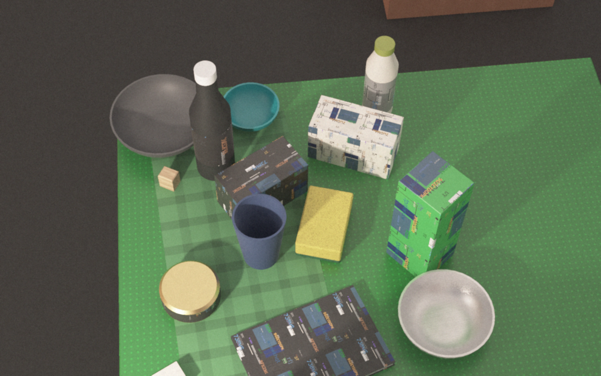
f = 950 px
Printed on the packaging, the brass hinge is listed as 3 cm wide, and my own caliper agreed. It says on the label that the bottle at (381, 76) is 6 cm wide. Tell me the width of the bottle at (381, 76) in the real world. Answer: 6 cm, as you mentioned.
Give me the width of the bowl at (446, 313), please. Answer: 16 cm
